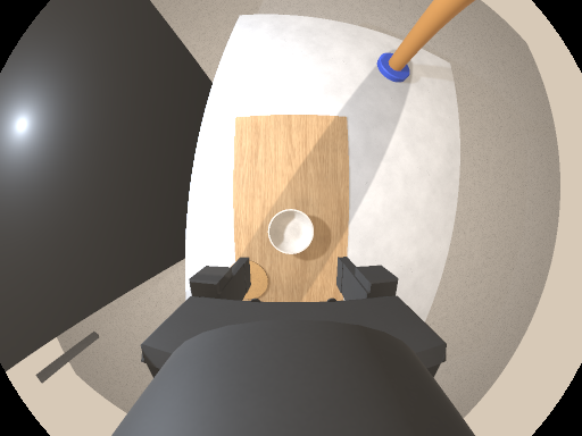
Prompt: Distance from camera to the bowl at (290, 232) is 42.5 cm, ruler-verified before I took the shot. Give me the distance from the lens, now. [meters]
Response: 0.425 meters

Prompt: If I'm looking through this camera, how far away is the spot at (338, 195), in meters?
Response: around 0.42 meters

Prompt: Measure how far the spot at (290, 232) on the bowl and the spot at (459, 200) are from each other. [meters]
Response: around 1.519 meters

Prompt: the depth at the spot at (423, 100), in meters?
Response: around 0.391 meters

